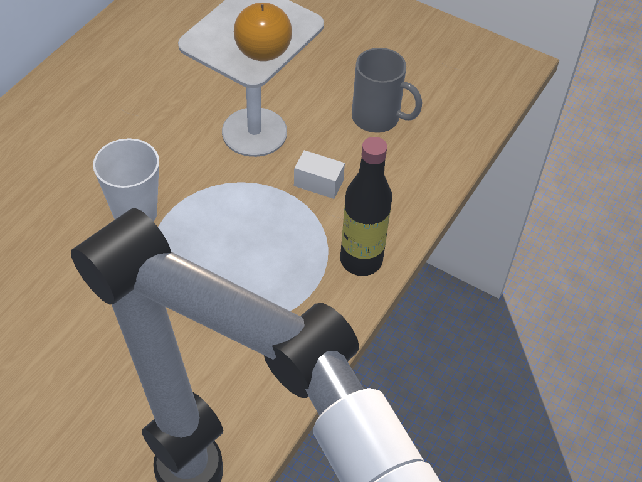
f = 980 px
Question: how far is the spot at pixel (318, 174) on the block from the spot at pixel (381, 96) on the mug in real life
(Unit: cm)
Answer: As the crow flies, the spot at pixel (381, 96) on the mug to the spot at pixel (318, 174) on the block is 15.8 cm.

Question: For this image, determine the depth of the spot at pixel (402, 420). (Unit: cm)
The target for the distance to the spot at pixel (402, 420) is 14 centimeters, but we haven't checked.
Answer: The camera depth at the spot at pixel (402, 420) is 213.5 cm.

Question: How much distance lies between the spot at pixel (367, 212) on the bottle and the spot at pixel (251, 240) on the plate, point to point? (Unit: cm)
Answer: The vector from the spot at pixel (367, 212) on the bottle to the spot at pixel (251, 240) on the plate has a length of 20.9 cm.

